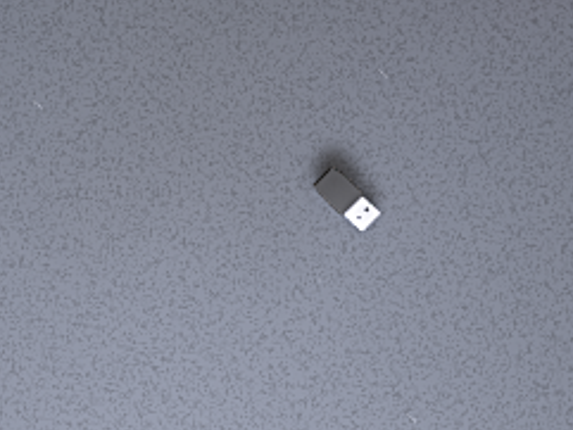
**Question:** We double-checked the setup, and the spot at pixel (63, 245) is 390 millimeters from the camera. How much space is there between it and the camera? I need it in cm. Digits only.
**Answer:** 39

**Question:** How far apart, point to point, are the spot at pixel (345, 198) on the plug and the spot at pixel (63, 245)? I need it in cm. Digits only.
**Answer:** 18.6

